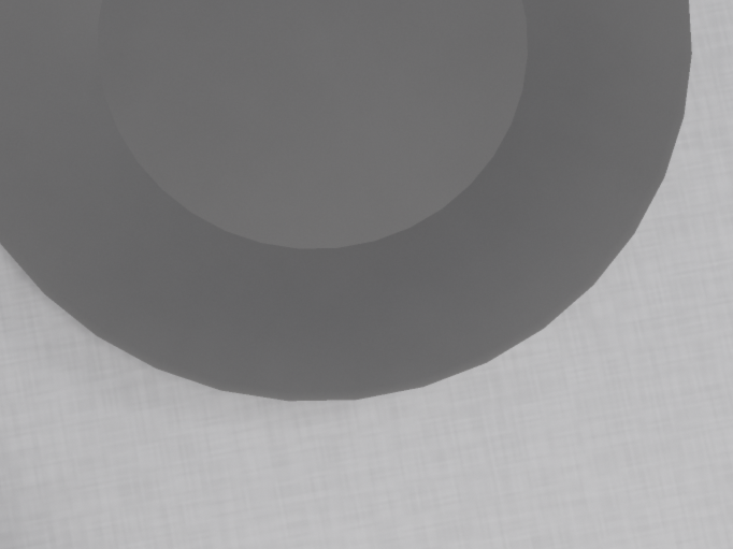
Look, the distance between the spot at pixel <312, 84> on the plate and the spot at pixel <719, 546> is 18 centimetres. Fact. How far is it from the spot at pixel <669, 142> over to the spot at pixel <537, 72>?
4.5 centimetres.

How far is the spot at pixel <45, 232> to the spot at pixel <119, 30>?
6.8 centimetres.

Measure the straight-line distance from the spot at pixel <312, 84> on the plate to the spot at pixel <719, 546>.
18 centimetres.

